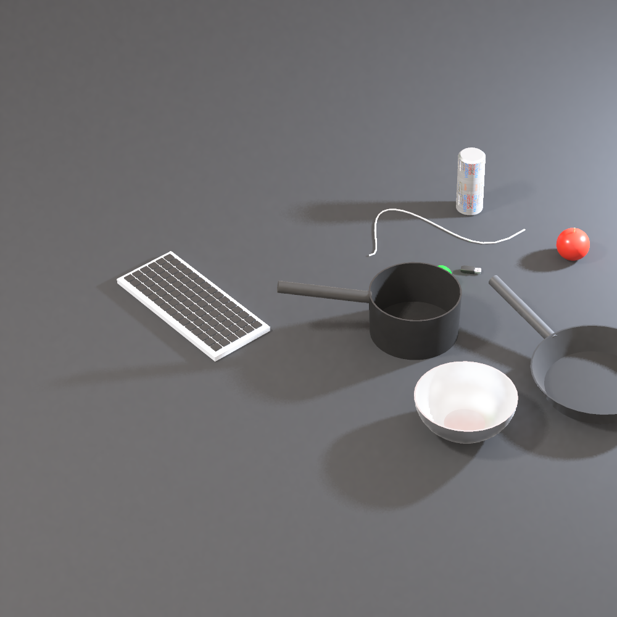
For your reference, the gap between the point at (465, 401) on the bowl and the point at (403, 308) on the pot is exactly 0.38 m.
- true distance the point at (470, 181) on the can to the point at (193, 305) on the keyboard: 0.82 m
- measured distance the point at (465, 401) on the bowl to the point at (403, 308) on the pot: 0.38 m
